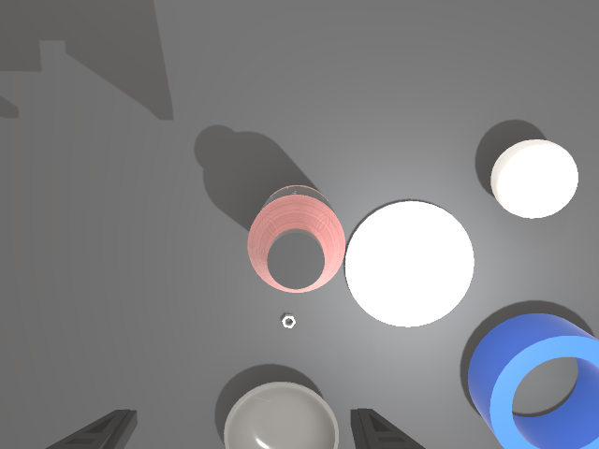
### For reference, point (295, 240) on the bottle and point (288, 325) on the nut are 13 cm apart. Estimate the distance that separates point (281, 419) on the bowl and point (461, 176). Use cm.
I get 20 cm.

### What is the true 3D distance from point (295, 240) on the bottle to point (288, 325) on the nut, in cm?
From what you told me, 13 cm.

